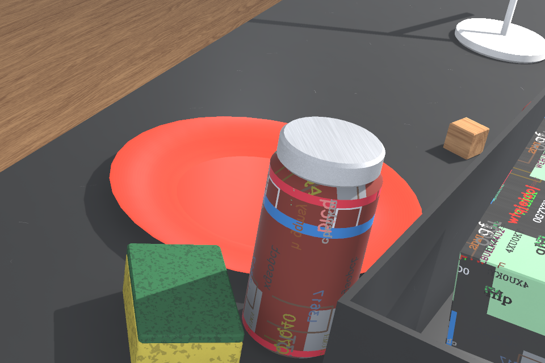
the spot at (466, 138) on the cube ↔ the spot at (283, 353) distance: 14.1 inches.
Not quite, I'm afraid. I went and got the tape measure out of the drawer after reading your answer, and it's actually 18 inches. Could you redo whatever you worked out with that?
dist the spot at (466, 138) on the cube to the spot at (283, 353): 18 inches.
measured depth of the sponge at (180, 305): 27.2 inches.
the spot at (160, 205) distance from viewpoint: 34.3 inches.
